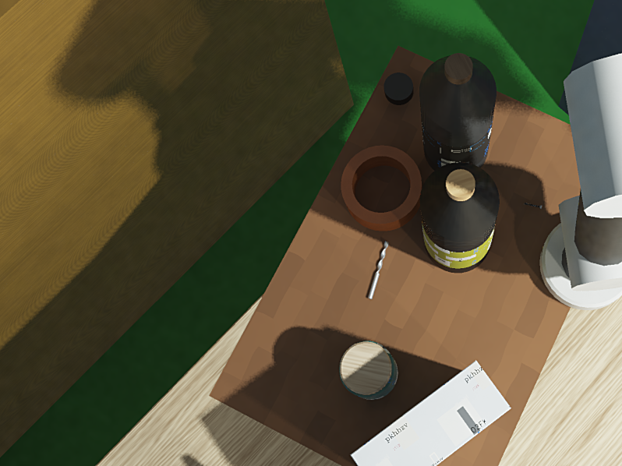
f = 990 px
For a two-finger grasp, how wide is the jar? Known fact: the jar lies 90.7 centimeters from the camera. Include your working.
Distance = 90.7 cm (as stated)
Endpoints: (342, 356), (395, 383)
Apparent size = √((395 - 342)² + (383 - 356)²) = 59 px
Real size = distance × apparent size / focal length = 90.7 × 59 / 990 = 5.4 cm
